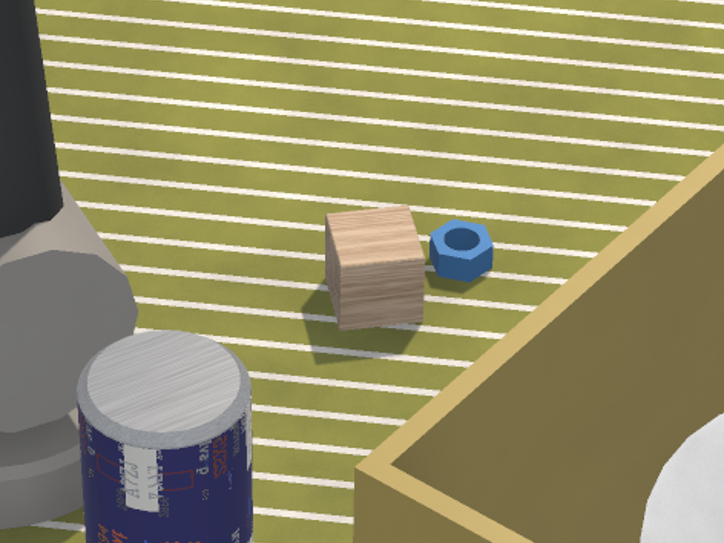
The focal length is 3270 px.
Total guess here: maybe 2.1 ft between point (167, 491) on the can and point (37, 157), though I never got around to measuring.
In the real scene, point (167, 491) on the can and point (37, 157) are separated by 0.5 ft, point to point.
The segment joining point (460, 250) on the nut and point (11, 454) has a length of 0.9 ft.
